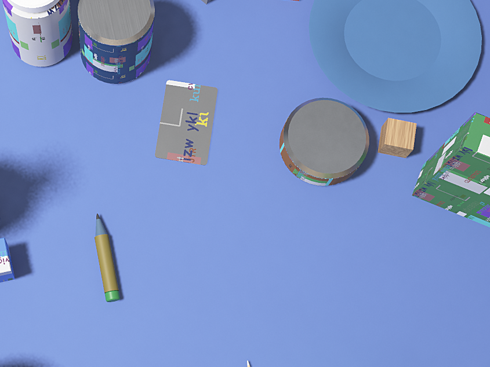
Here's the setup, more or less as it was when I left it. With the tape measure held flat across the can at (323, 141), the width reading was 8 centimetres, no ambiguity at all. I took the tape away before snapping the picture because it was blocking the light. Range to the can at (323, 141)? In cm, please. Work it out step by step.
Physical size = 8.0 cm (from the question)
Edges: (287, 117), (359, 165)
Size in pixels = √((359 − 287)² + (165 − 117)²) = 87 px
Focal length ≈ 1050 px
Depth = focal length × physical size ÷ size in pixels = 1050 × 8.0 ÷ 87 = 96.6 cm
